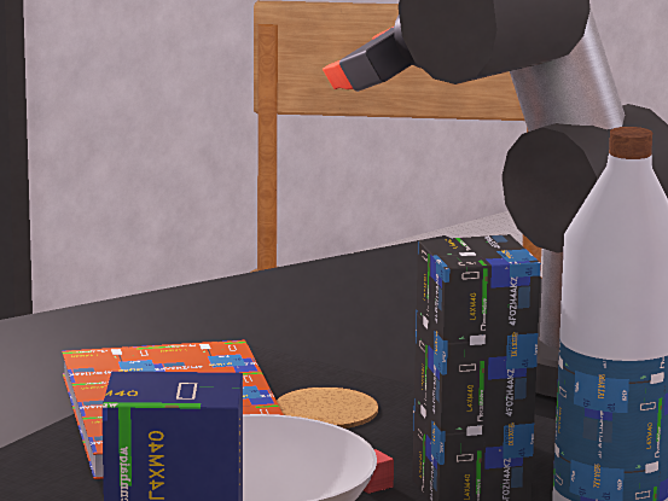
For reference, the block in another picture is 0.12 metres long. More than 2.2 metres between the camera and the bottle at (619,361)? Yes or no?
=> no
